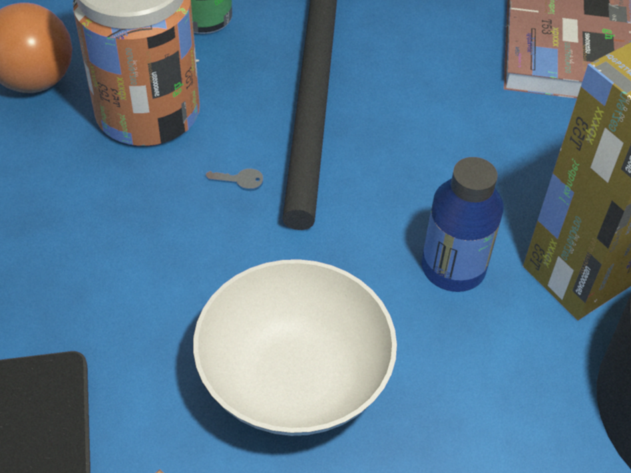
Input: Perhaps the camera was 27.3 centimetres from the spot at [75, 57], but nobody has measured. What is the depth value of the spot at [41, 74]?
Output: 82.4 centimetres.
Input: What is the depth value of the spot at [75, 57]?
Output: 89.2 centimetres.
